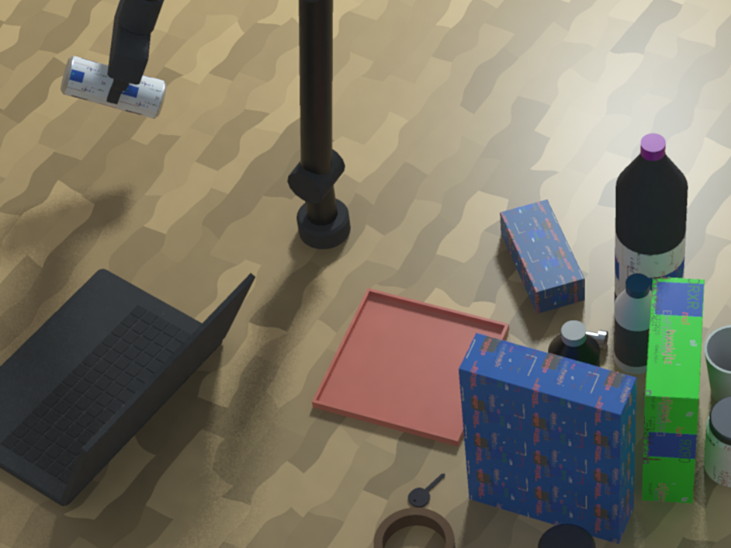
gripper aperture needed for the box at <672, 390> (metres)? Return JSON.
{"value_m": 0.06}

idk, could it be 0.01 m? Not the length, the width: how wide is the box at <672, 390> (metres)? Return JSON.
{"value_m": 0.06}

